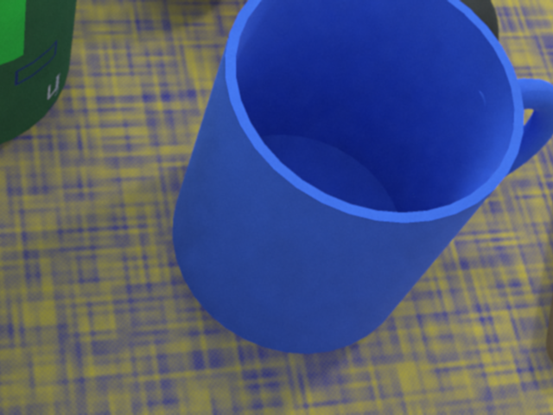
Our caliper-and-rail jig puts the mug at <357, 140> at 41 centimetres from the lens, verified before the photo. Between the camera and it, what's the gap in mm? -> 410
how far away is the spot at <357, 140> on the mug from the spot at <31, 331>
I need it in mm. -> 139
